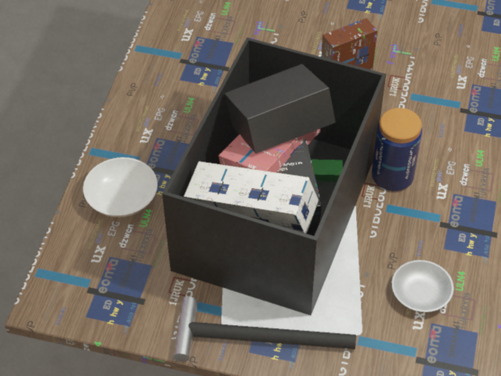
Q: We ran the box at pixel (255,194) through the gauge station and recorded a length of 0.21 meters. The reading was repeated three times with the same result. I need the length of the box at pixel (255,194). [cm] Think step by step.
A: Physical span = 21.0 cm (from the question)
No estimate is needed, so the answer is 21.0 cm.
